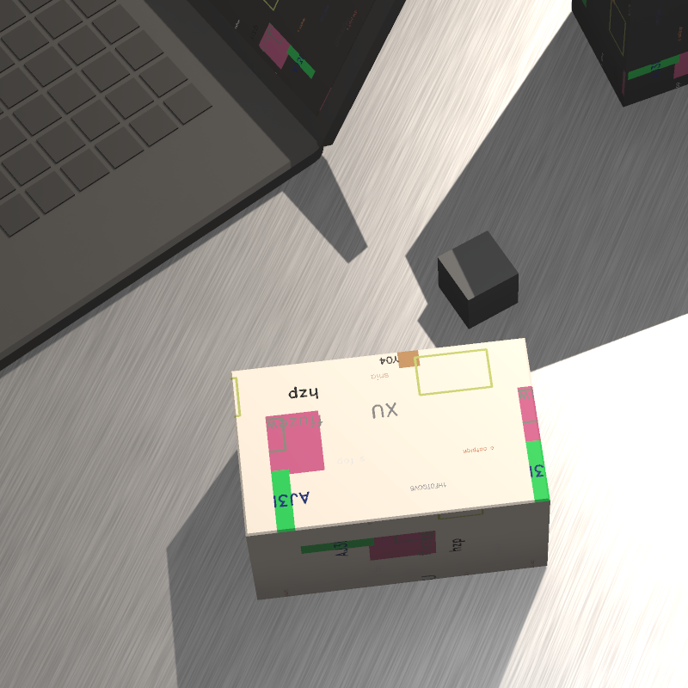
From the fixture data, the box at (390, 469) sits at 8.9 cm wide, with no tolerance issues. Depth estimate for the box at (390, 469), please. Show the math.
Actual size = 8.9 cm (from the question)
Edges: (240, 486), (542, 450)
Size in the image = sqrt((542 - 240)^2 + (486 - 450)^2) = 304 px
Focal length: about 2750 px
Depth = focal length * actual size / size in the image = 2750 * 8.9 / 304 = 80.5 cm
